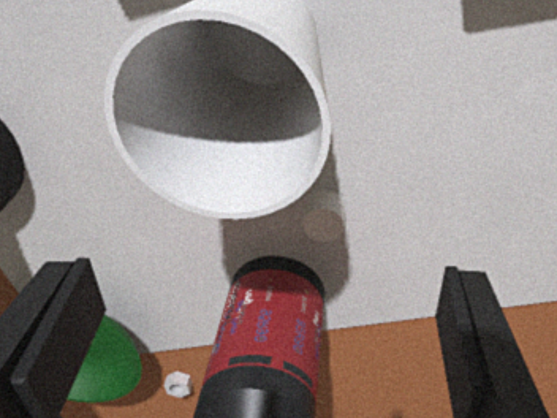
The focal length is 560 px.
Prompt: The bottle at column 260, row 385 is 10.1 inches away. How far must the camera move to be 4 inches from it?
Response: It works out to 6.1 inches.

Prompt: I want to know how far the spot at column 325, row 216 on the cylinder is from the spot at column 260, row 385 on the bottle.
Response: I get 3.6 inches.

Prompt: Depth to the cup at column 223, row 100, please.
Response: 10 inches.

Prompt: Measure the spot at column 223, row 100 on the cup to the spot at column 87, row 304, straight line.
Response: 7.1 inches

